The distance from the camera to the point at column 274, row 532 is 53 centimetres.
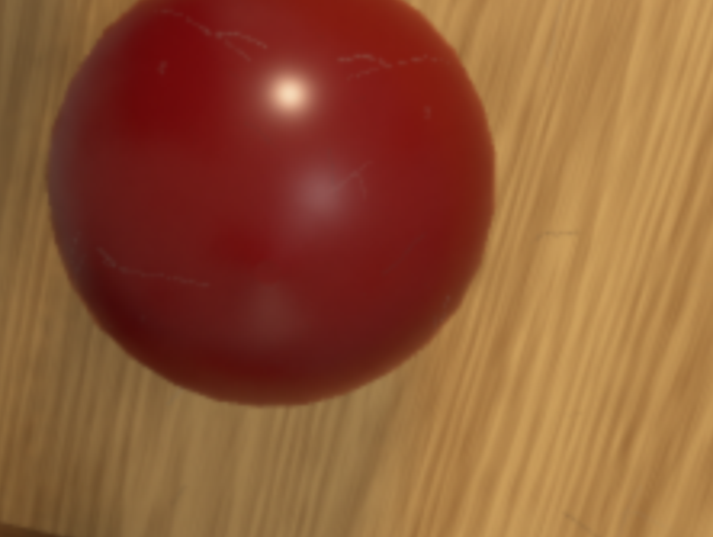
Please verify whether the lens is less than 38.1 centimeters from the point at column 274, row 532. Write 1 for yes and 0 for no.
0
